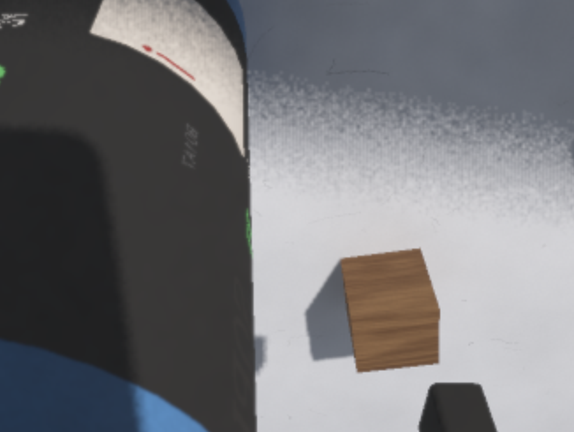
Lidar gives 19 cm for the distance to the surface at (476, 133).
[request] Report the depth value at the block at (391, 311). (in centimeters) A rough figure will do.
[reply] 20 cm
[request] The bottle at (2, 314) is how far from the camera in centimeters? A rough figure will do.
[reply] 6 cm
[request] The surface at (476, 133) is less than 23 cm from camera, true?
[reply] yep
